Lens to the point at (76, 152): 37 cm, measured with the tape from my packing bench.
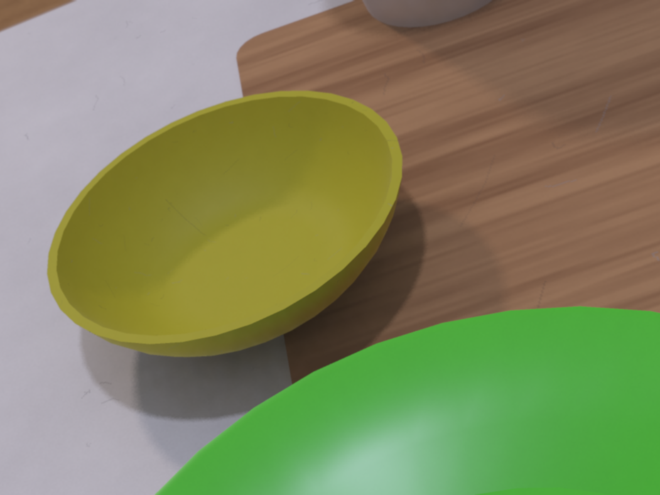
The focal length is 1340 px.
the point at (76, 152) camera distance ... 37 cm.
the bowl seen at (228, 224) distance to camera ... 32 cm.
